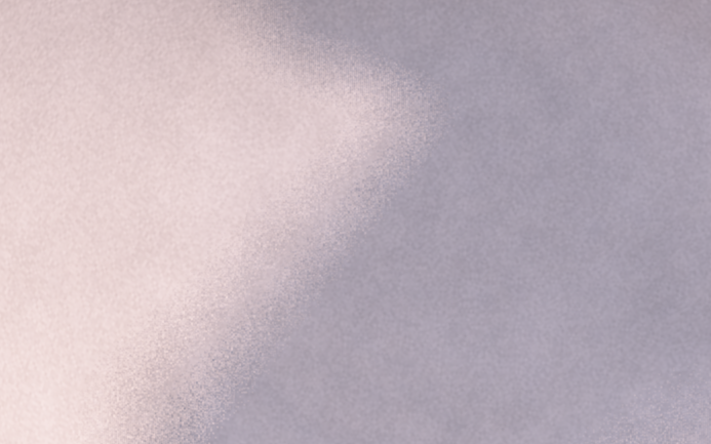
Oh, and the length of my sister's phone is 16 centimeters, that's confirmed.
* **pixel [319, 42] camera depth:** 27.2 centimeters
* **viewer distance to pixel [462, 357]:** 27.1 centimeters
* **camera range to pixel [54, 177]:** 25.6 centimeters
